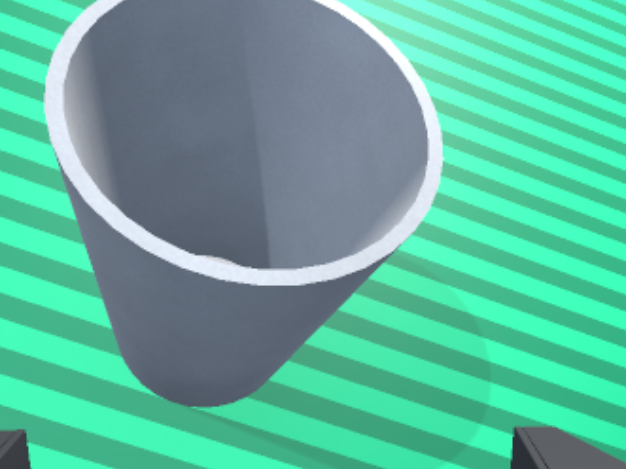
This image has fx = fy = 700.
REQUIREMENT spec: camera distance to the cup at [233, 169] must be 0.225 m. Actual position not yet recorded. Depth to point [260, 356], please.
0.157 m
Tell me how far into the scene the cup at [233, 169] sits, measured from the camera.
0.193 m
